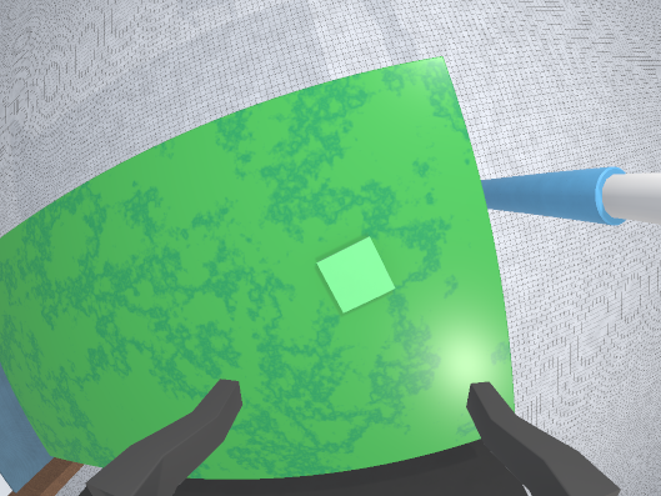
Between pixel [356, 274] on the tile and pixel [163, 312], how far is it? 12.1 in
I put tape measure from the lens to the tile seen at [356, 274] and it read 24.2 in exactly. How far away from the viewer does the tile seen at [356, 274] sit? 24.2 in
